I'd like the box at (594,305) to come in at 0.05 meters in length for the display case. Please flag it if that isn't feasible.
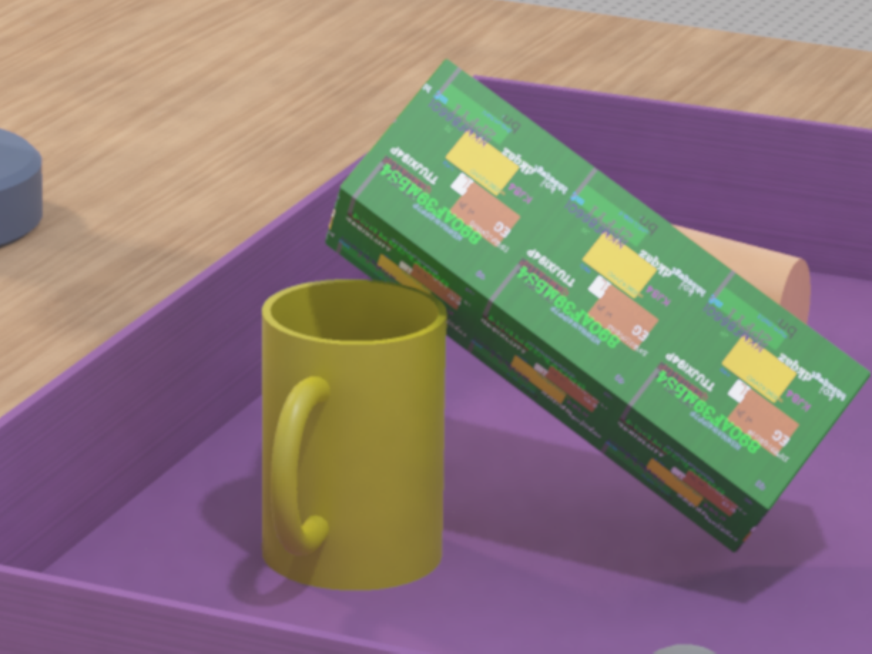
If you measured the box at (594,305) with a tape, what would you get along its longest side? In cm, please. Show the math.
Depth ≈ 148.7 cm
Edges: (376, 143), (803, 463)
Size in pixels = √((803 - 376)² + (463 - 143)²) = 534 px
Focal length ≈ 3940 px
True size = depth · size in pixels / focal length = 148.7 · 534 / 3940 = 20.2 cm
